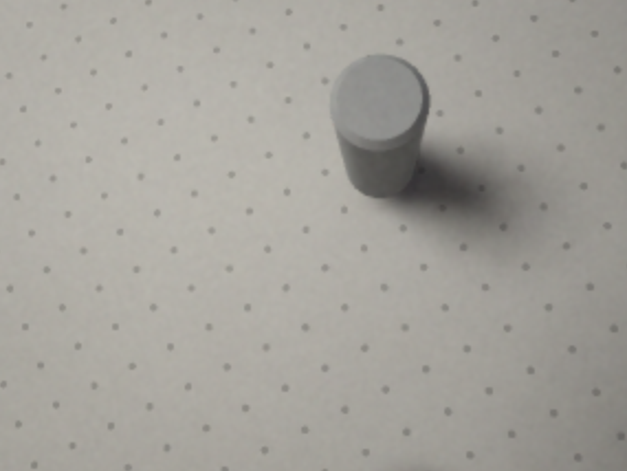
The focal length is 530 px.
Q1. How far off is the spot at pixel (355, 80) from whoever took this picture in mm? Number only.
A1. 90

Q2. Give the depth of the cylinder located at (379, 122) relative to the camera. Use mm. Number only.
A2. 88

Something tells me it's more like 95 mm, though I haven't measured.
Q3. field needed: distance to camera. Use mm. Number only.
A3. 88

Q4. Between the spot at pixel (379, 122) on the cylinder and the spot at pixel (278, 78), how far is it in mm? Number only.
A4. 61

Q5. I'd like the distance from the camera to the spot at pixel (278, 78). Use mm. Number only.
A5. 141

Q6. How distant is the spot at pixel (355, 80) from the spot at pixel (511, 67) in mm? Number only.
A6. 64

